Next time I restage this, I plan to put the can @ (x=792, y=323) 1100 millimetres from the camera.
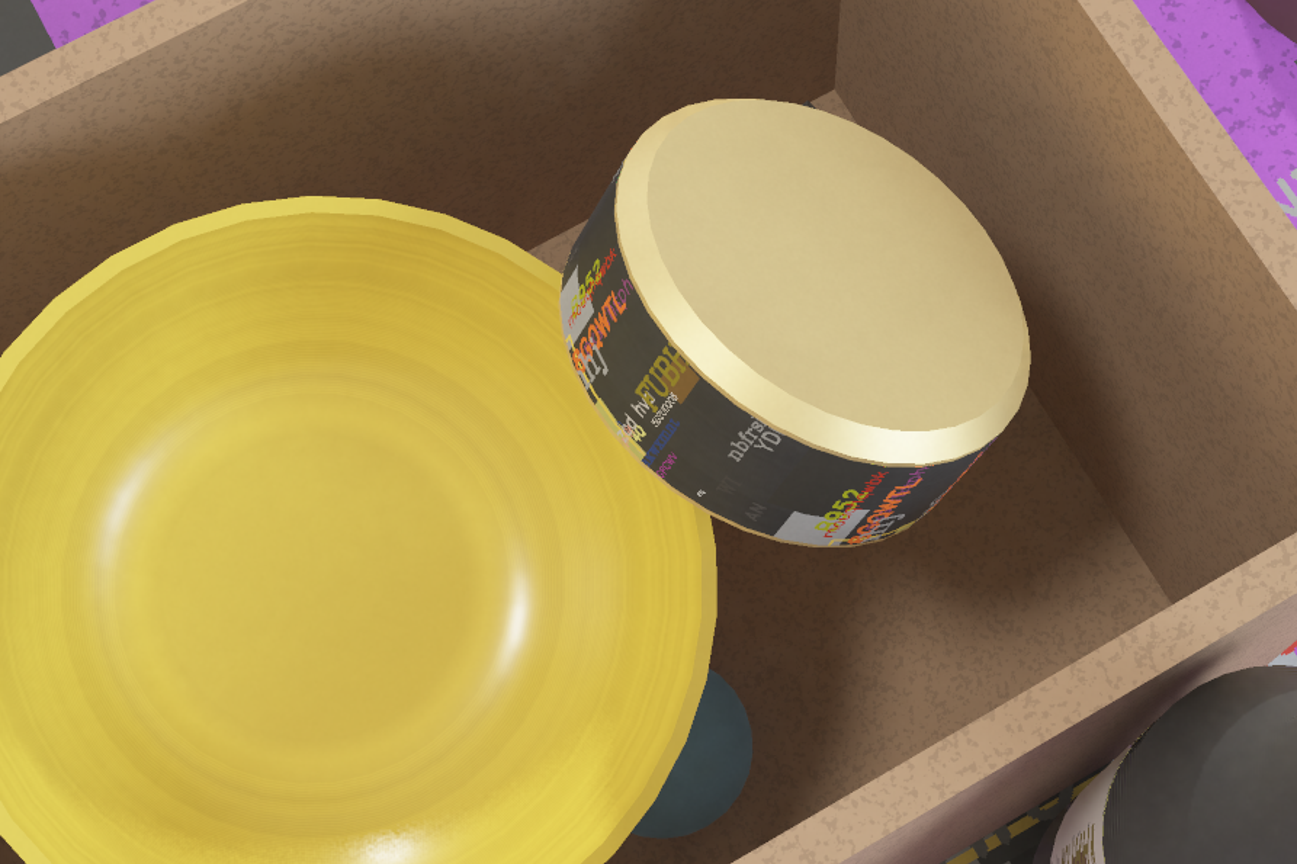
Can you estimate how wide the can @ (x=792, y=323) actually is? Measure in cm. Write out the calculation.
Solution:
Distance from the camera ~ 36.6 cm
Opposite edges: (602, 197), (983, 451)
Size in the image = sqrt((983 - 602)**2 + (451 - 197)**2) = 458 px
Focal length ~ 2070 px
True size = distance from the camera * size in the image / focal length = 36.6 * 458 / 2070 = 8.1 cm
